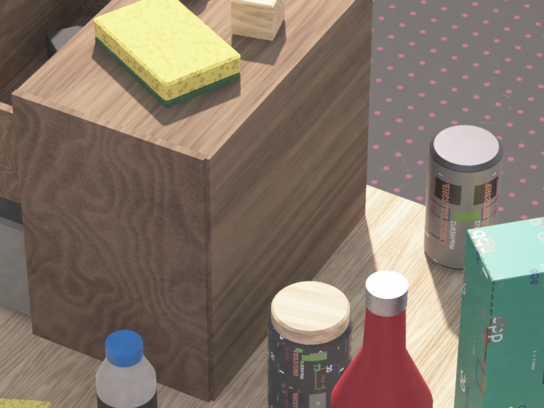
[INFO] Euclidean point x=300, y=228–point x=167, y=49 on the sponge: 0.24 m
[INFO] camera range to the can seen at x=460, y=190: 2.03 m
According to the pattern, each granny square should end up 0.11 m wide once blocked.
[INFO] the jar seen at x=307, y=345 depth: 1.82 m
